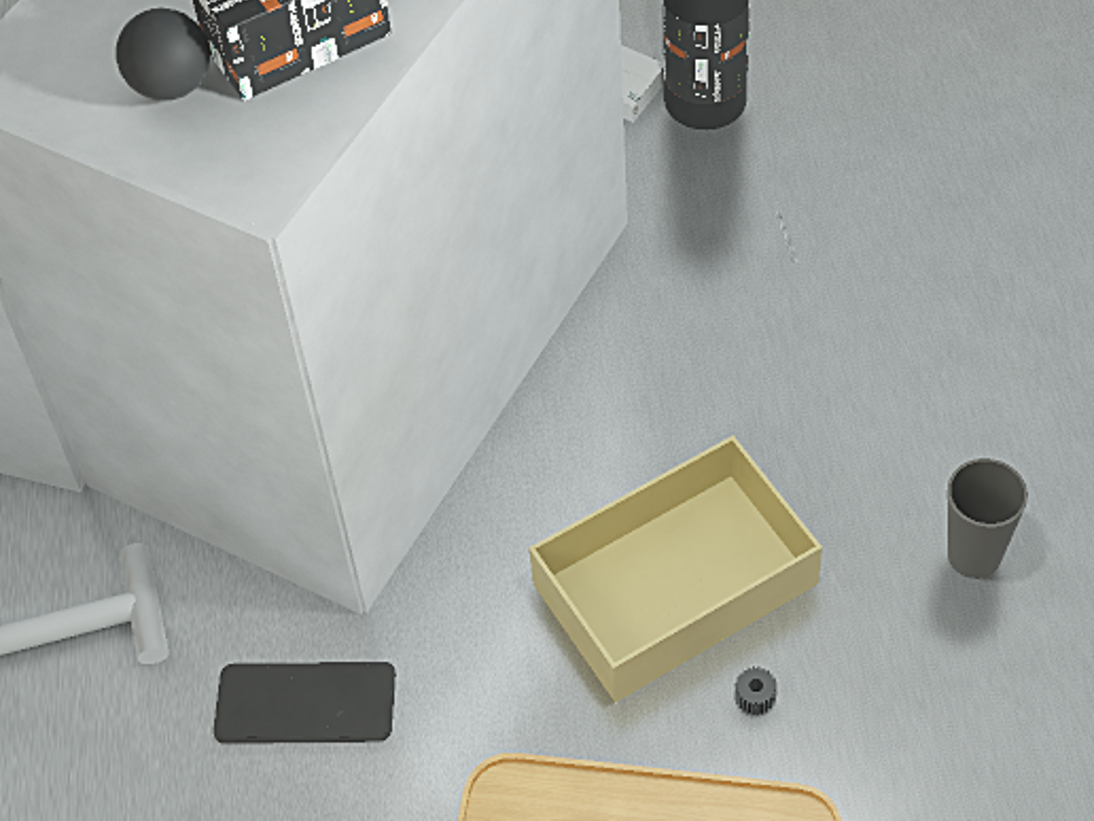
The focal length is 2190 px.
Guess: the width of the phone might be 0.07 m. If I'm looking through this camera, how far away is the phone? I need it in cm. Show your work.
Actual size ~ 7.1 cm
Endpoints: (304, 662), (305, 740)
Size in pixels = sqrt((305 - 304)**2 + (740 - 662)**2) = 78 px
Distance from the camera = focal length * actual size / size in pixels = 2190 * 7.1 / 78 = 199.3 cm
